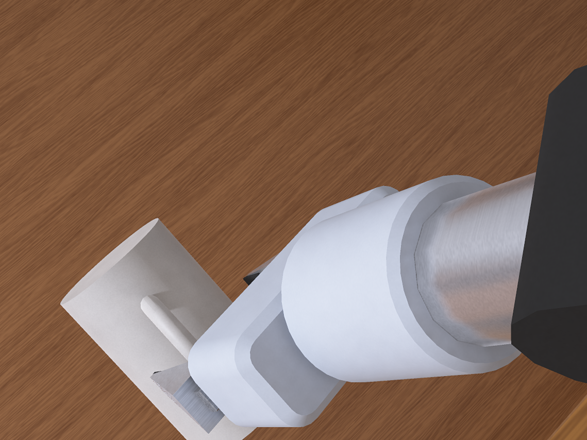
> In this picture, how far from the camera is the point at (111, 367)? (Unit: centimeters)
143.6
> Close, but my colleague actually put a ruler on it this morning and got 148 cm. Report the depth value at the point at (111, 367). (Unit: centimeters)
148
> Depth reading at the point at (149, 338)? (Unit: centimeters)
49.2
